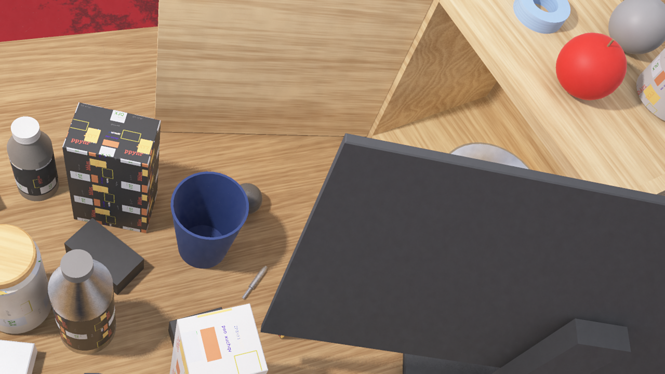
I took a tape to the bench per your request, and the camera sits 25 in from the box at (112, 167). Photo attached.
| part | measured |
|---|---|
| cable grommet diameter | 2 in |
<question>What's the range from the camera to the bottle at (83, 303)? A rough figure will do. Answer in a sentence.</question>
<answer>It's 23 in away.</answer>
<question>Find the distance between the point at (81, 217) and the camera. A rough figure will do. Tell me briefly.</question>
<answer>29 in.</answer>
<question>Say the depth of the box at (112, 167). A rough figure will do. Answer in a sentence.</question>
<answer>The stated value is 25 in.</answer>
